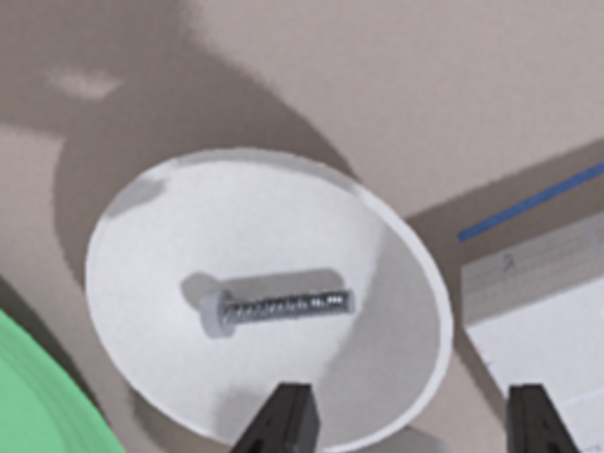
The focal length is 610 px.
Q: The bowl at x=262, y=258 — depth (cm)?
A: 18.7
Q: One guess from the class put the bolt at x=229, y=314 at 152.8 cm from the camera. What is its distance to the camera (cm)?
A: 18.7
